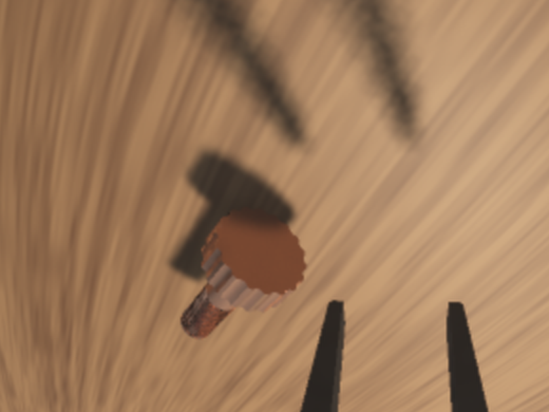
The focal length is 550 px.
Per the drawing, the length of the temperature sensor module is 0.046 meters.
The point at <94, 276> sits 0.21 meters from the camera.
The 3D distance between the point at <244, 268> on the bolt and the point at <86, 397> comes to 0.22 meters.
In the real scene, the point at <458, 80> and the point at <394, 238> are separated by 0.06 meters, point to point.
